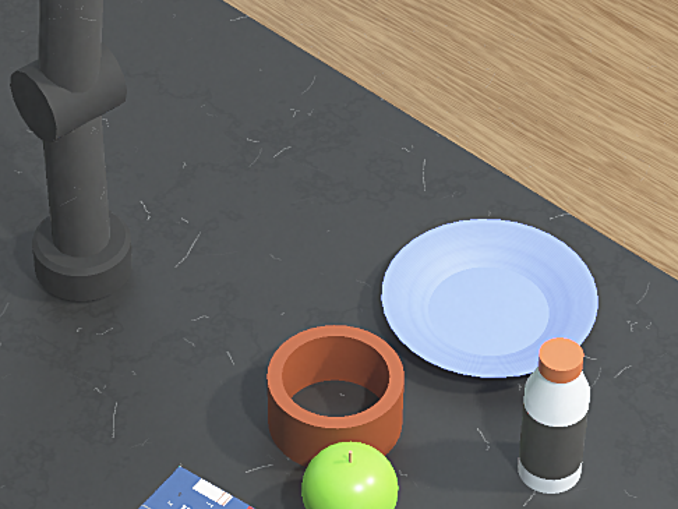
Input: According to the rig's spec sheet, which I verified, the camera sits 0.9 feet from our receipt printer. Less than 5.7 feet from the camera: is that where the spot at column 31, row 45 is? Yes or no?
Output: no
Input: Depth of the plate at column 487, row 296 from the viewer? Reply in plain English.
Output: Close to 6.6 feet.
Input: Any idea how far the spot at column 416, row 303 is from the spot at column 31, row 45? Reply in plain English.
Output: Estimated: 1.4 feet.
